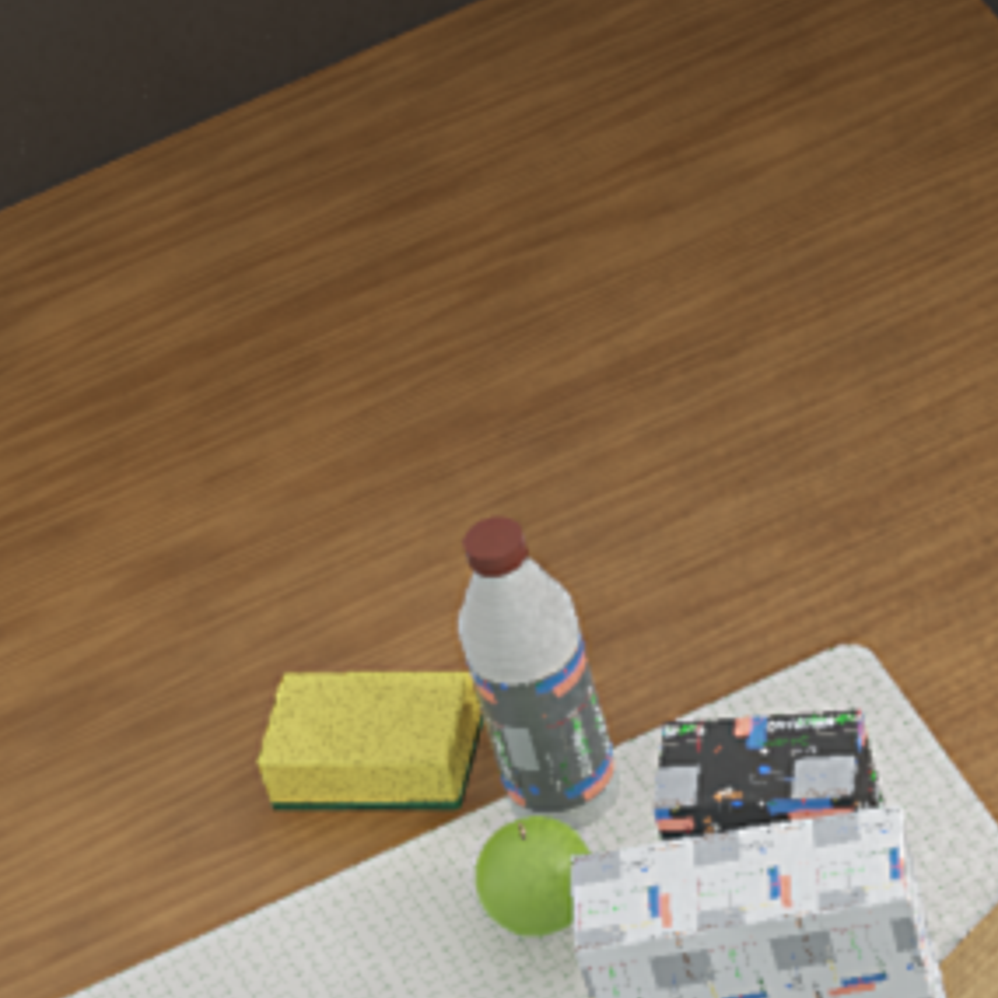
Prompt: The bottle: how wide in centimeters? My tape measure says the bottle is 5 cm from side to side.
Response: 5 cm

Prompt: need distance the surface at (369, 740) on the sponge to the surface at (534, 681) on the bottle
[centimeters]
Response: 12 cm

